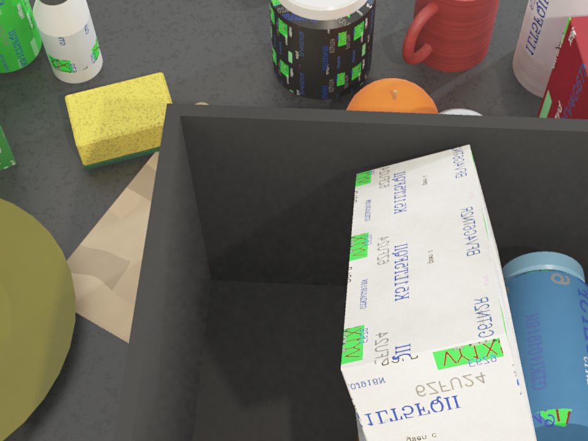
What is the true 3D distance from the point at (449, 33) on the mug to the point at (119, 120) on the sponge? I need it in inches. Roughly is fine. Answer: Close to 12 inches.
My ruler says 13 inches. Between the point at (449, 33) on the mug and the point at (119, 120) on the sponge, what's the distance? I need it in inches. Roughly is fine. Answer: It comes to 13 inches.
